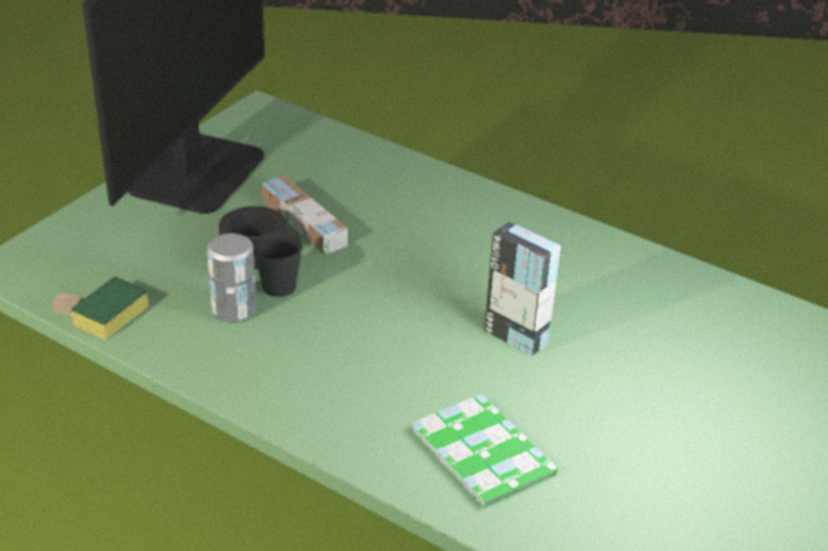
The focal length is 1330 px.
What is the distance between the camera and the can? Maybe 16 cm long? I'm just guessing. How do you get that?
Physical size: about 13.2 cm
Edge pixels: (228, 234), (235, 322)
Size in the image = sqrt((235 - 228)^2 + (322 - 234)^2) = 88 px
Depth = focal length * physical size / size in the image = 1330 * 13.2 / 88 = 199.5 cm
